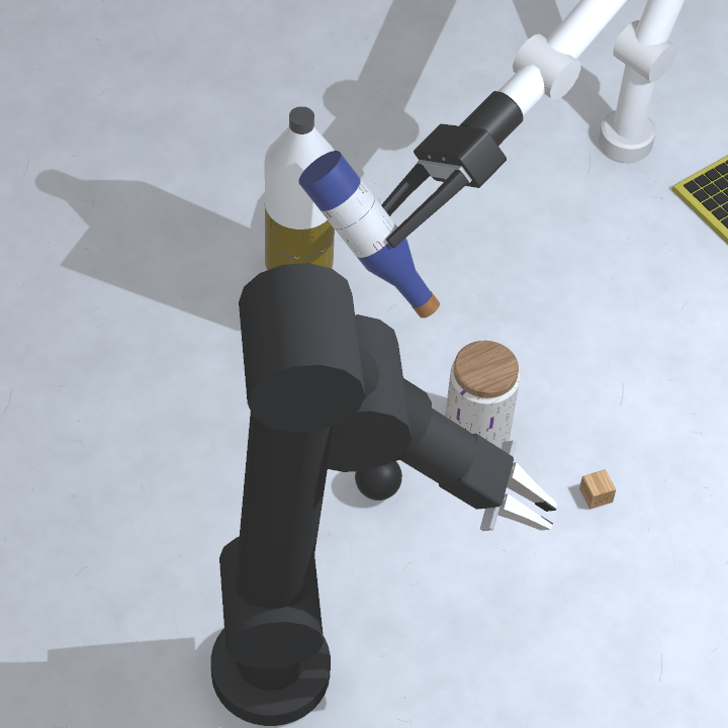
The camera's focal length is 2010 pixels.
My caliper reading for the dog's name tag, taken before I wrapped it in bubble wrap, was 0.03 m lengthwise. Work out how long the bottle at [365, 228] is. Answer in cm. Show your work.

Distance ~ 237.0 cm
Endpoints: (314, 160), (432, 313)
Size in pixels = sqrt((432 - 314)**2 + (313 - 160)**2) = 193 px
Physical size = distance * size in pixels / focal length = 237.0 * 193 / 2010 = 22.8 cm
